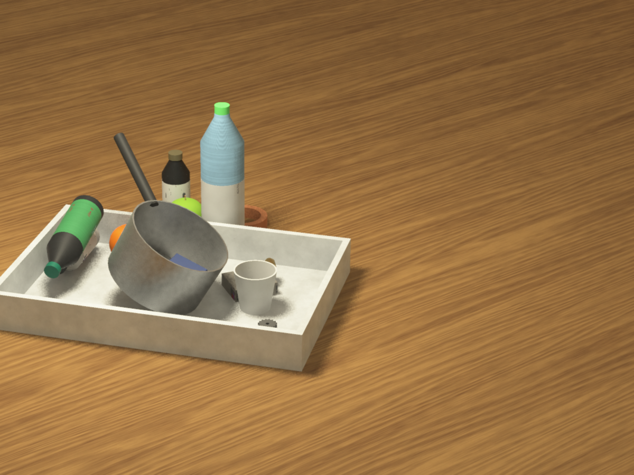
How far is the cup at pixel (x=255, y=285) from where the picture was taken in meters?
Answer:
3.02 m
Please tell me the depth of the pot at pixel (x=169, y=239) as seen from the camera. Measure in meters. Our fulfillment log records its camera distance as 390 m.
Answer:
Roughly 3.14 m. The 390 m figure must have the wrong number or unit.
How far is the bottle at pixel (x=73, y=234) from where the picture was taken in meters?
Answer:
3.11 m
